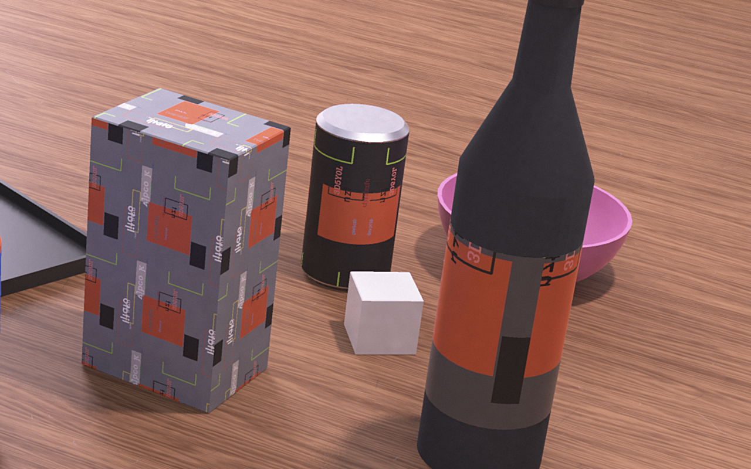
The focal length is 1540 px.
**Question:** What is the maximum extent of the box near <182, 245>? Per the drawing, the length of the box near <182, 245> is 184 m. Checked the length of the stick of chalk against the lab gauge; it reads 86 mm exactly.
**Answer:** I think there's been a mix-up: it looks like 184 mm, not 184 m.

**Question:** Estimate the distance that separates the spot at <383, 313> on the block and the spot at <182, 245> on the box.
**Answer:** 169 mm.

